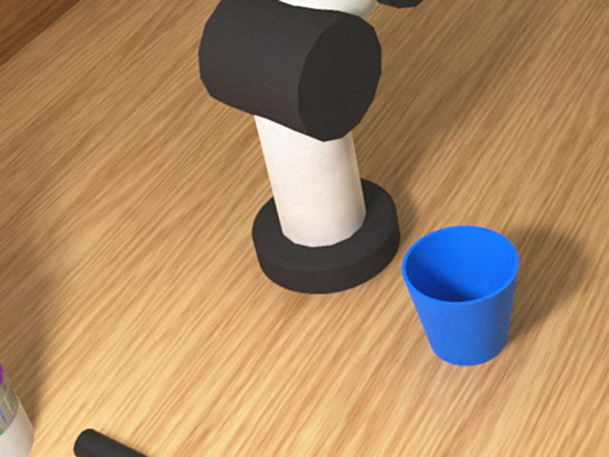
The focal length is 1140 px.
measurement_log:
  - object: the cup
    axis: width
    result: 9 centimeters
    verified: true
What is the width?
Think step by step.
Actual span = 9.0 cm, as given
So the width is 9.0 cm.
